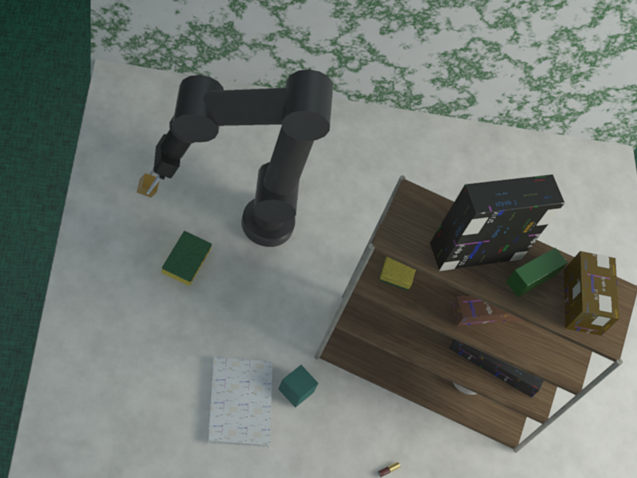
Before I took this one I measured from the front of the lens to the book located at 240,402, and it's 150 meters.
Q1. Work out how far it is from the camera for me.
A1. About 2.1 meters, going by the photo. Is 150 meters a typo?

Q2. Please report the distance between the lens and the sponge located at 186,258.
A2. Around 2.24 meters.

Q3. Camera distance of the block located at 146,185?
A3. Depth: 2.22 meters.

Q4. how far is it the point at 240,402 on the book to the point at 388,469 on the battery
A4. ~0.35 meters

